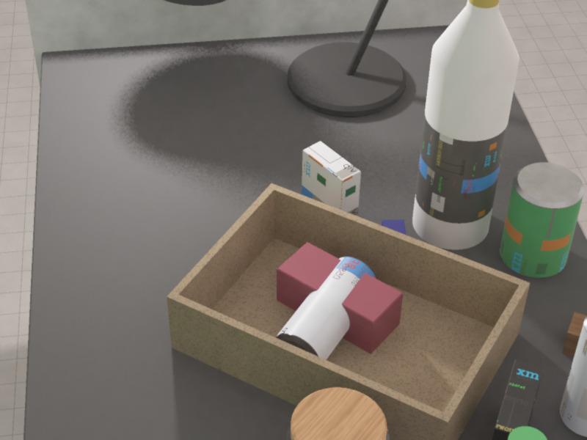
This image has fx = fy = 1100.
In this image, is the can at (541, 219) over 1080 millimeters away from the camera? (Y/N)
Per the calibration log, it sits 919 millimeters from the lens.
N

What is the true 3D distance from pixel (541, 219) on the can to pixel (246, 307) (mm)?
I get 257 millimeters.

